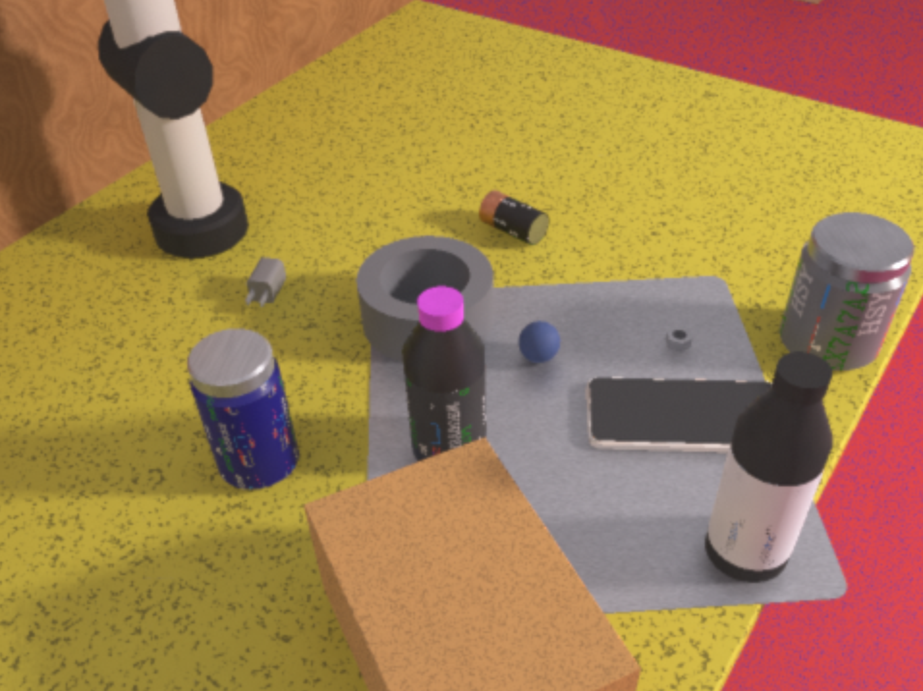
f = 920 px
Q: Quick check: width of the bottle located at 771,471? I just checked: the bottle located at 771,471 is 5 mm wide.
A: Roughly 5 cm. The 5 mm figure must have the wrong number or unit.
